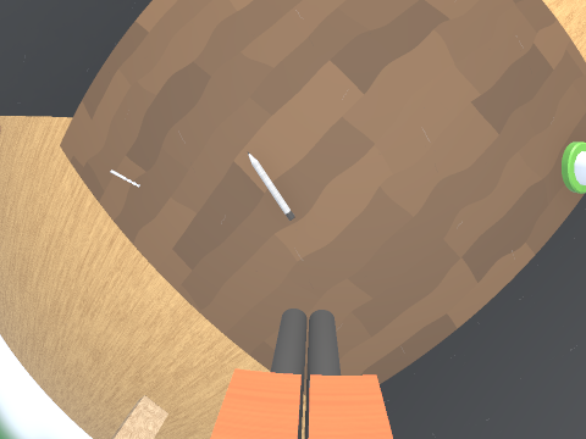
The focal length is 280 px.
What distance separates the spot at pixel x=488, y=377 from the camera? About 37.4cm from the camera.
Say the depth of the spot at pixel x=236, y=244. The spot at pixel x=236, y=244 sits about 41.9cm away.
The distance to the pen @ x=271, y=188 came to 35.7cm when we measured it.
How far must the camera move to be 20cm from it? That would be 15.7cm.
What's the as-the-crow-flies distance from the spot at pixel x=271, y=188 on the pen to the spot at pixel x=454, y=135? 25cm
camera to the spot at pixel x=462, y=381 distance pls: The camera is 39.2cm from the spot at pixel x=462, y=381.
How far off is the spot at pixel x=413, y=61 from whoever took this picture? The camera is 30.2cm from the spot at pixel x=413, y=61.
